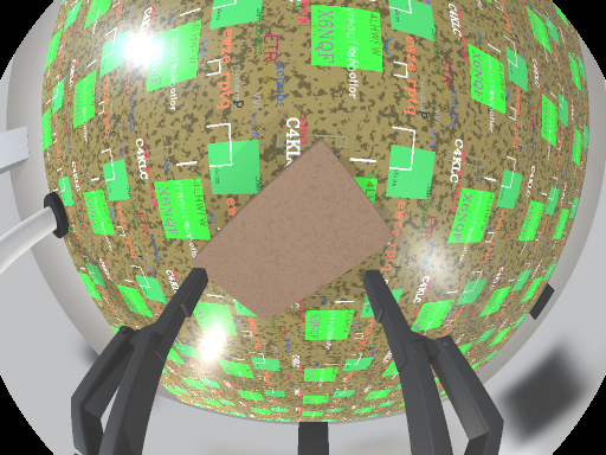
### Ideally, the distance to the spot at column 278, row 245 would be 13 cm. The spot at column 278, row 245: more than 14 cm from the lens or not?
yes

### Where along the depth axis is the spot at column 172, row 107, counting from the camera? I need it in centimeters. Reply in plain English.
Close to 15 cm.

